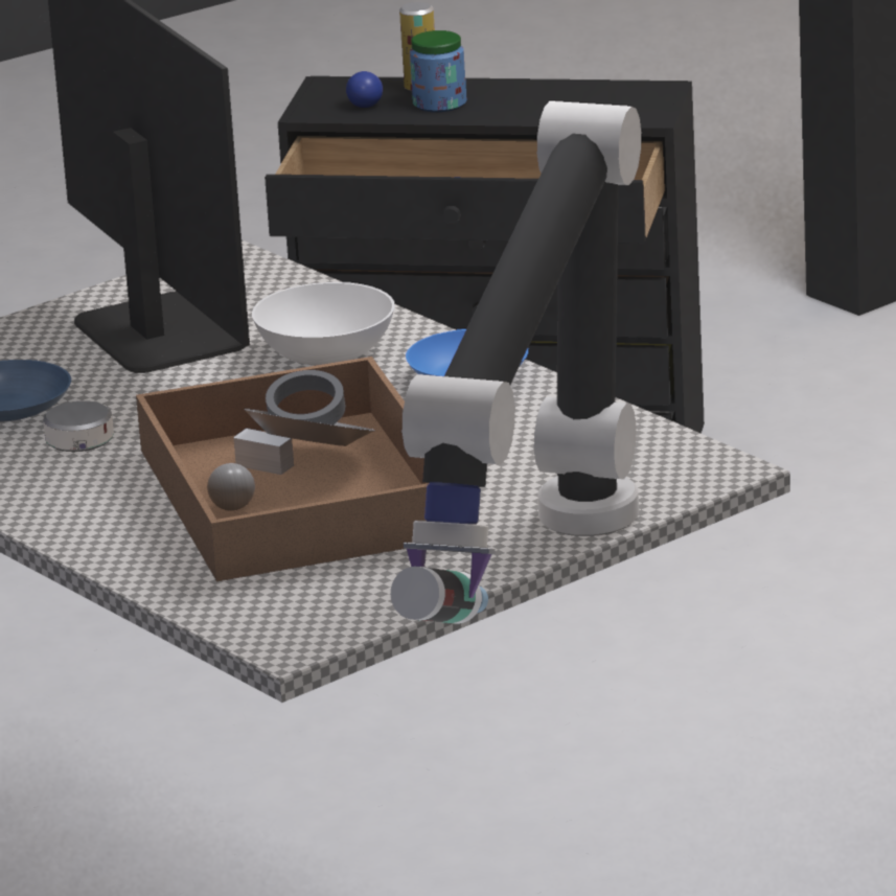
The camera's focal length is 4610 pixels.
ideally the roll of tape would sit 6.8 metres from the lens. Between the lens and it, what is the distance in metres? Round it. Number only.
5.7
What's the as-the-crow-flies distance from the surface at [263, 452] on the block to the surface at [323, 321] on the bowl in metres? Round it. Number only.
0.4
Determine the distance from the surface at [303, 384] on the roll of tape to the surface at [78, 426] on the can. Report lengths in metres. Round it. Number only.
0.3
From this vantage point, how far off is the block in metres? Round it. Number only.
5.6
